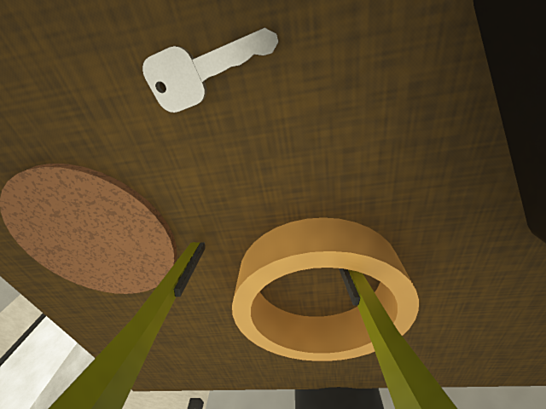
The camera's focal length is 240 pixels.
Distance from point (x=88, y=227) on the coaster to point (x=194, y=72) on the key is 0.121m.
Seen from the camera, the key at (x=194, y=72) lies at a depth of 0.101m.
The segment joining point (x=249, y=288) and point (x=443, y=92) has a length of 0.136m.
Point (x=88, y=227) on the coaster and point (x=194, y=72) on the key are 0.121m apart.
